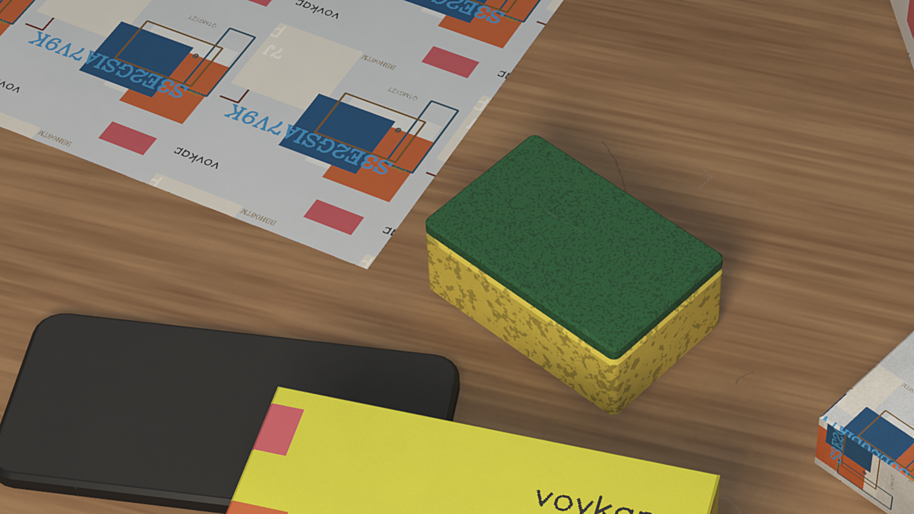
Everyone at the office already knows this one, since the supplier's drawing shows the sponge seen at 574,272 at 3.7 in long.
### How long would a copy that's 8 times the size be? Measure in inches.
29.6 in

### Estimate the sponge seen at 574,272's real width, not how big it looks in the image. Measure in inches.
about 2.6 in

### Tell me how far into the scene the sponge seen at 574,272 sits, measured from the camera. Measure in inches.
about 35 in

